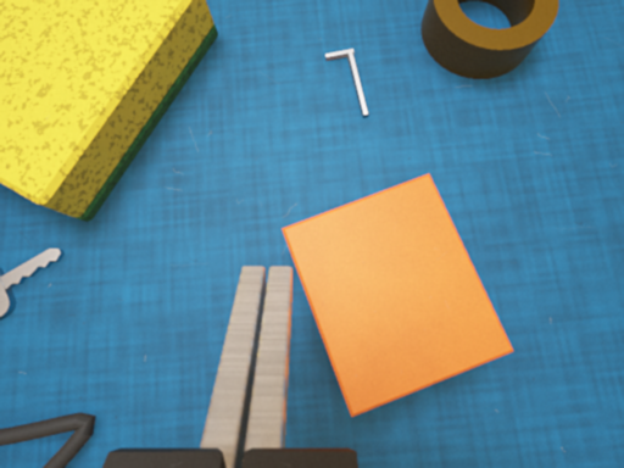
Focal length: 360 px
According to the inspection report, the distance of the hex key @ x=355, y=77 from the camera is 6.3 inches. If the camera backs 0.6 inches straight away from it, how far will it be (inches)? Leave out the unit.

6.9

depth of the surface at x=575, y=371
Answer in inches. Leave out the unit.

5.3

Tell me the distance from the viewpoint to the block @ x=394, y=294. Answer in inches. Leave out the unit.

4.4

